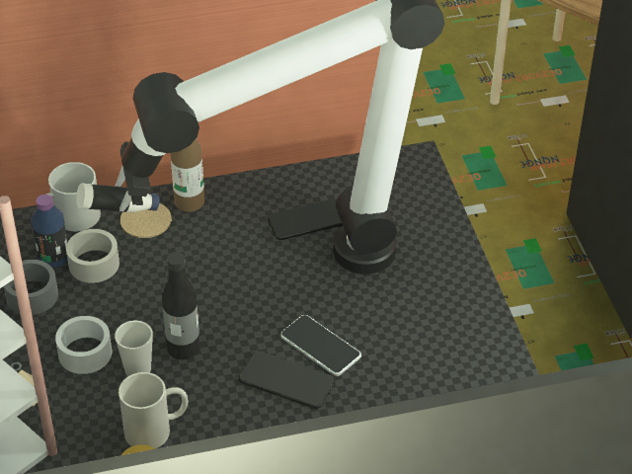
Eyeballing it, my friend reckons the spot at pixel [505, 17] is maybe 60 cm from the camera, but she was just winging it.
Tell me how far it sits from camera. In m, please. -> 4.39 meters
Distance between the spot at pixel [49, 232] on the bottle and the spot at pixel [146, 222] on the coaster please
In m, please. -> 0.22 meters
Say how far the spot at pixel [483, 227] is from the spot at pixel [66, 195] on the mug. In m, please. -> 1.65 meters
